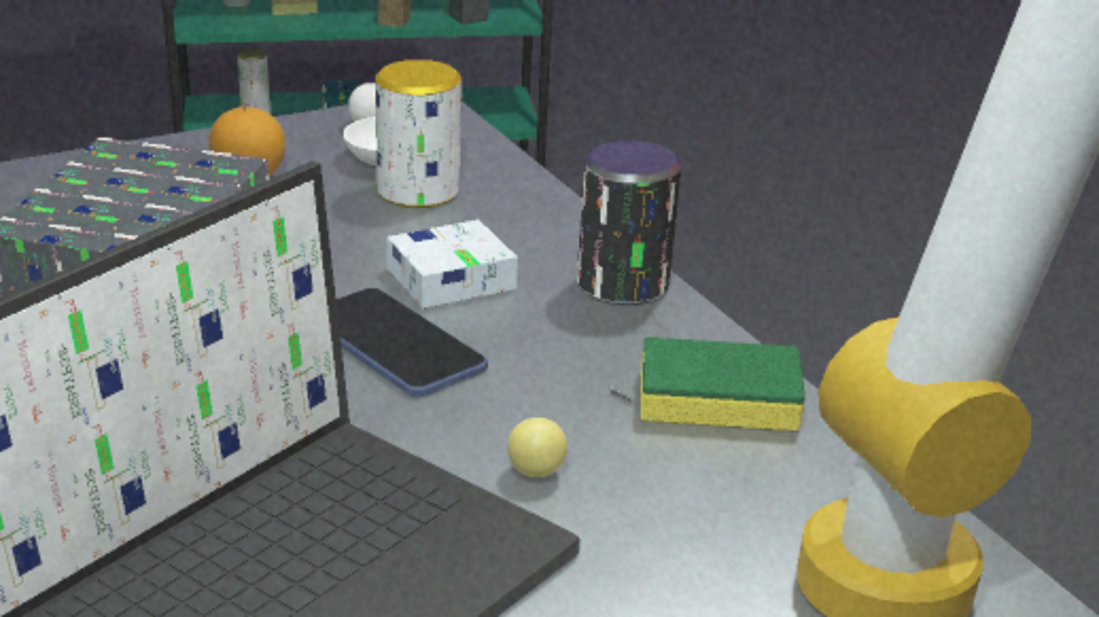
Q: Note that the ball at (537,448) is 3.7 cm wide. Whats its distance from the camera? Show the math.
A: Real size = 3.7 cm (your figure)
Edge pixels: (508, 447), (565, 447)
Size in pixels = 565 - 508 = 57 px
Focal length: about 1560 px
Depth = focal length * real size / size in pixels = 1560 * 3.7 / 57 = 101.3 cm
